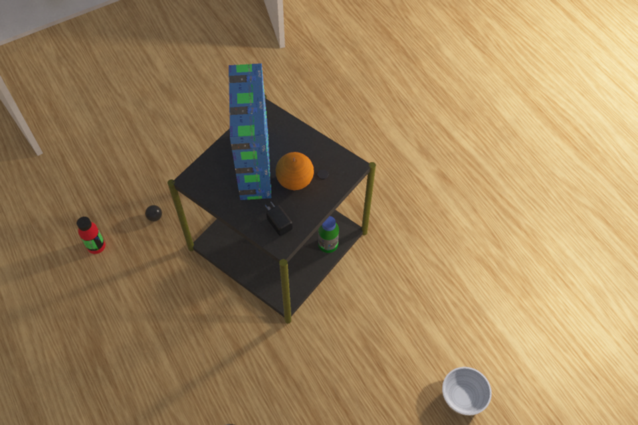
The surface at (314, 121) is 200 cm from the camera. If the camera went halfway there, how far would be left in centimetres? 100 cm
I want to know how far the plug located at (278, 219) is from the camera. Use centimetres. 145 cm
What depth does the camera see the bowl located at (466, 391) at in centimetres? 160 cm
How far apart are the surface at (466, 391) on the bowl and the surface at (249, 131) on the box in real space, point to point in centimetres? 77 cm
